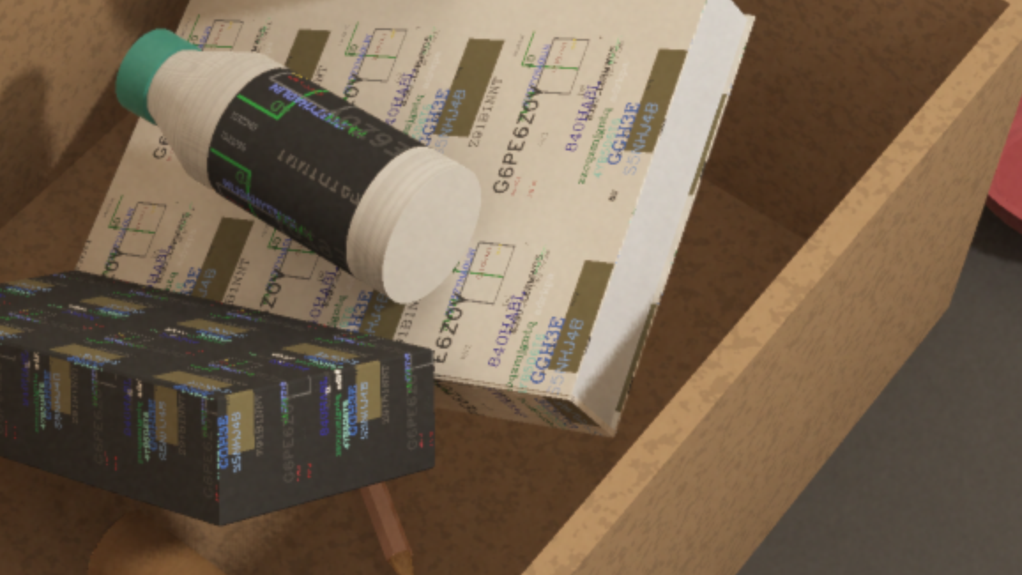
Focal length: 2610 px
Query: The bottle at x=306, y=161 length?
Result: 132 mm
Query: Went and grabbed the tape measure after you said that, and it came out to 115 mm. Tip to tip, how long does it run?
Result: 115 mm
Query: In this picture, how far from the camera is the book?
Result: 743 mm
